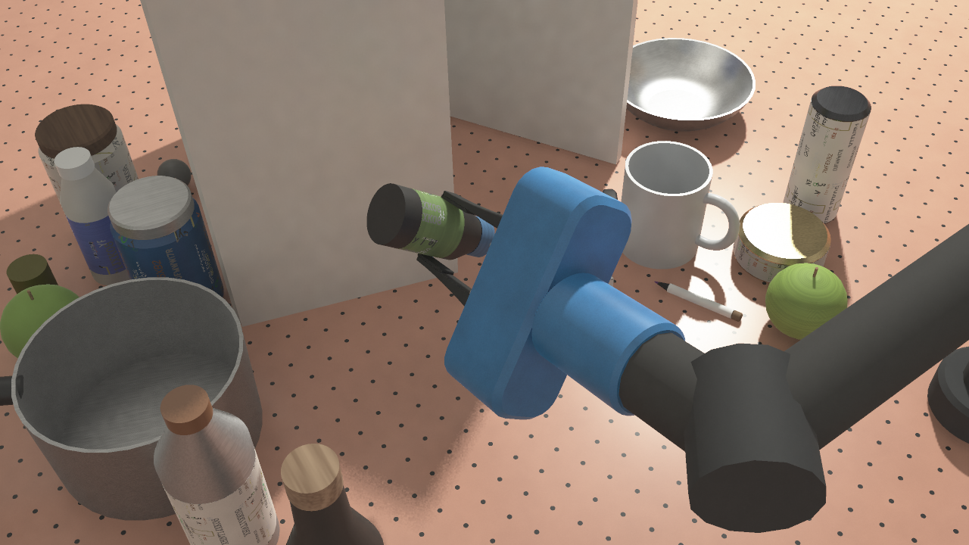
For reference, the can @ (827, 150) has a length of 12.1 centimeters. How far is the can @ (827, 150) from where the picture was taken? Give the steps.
Physical size ≈ 12.1 cm (from the question)
Edge pixels: (807, 209), (846, 87)
Size in pixels = √((846 - 807)² + (209 - 87)²) = 128 px
Focal length ≈ 960 px
Depth = focal length × physical size / size in pixels = 960 × 12.1 / 128 = 90.8 cm
